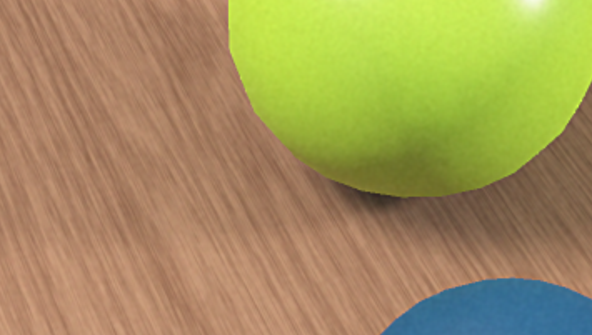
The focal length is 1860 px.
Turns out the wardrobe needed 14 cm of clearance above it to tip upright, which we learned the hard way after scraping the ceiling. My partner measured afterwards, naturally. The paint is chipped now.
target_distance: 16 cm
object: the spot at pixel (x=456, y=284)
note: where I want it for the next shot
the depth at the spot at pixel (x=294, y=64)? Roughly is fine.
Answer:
Estimated at 33 cm.
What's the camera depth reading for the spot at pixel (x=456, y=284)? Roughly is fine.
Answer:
Somewhere near 35 cm.
